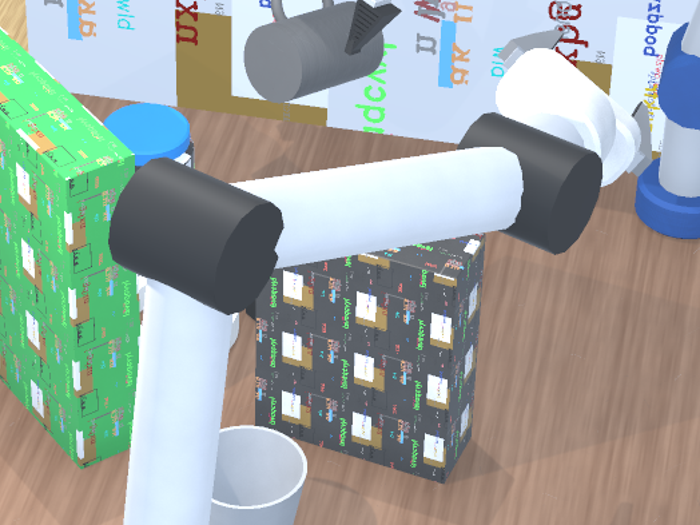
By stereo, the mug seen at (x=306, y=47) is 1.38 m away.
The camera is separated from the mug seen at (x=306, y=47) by 1.38 m.
